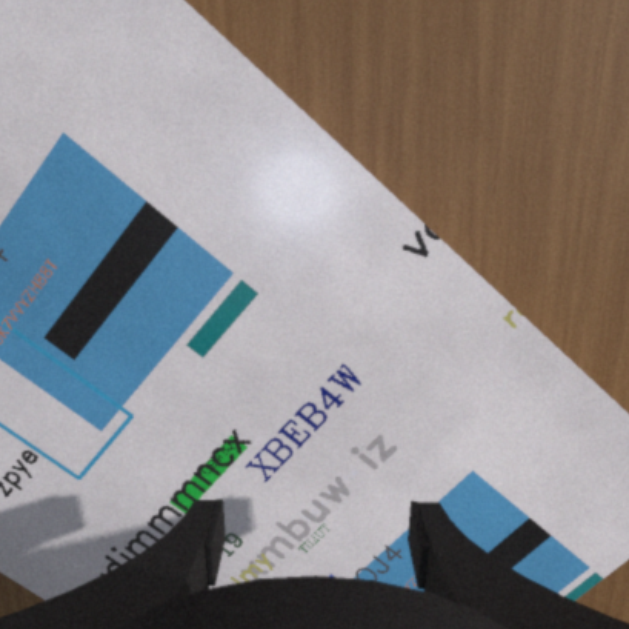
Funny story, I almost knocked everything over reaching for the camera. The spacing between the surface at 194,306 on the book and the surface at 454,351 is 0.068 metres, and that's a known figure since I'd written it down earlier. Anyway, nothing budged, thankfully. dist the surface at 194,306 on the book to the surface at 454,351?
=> 0.068 metres.
